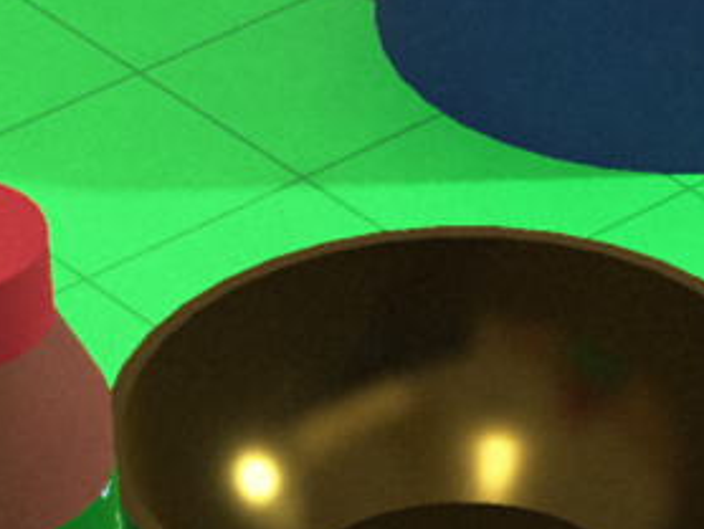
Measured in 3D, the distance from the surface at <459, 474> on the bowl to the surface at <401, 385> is 0.016 meters.
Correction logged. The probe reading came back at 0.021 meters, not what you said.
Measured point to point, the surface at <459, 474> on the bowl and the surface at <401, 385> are 0.021 meters apart.
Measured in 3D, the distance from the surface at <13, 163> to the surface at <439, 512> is 0.168 meters.
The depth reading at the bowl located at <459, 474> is 1.033 meters.
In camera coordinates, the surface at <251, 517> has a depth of 1.016 meters.
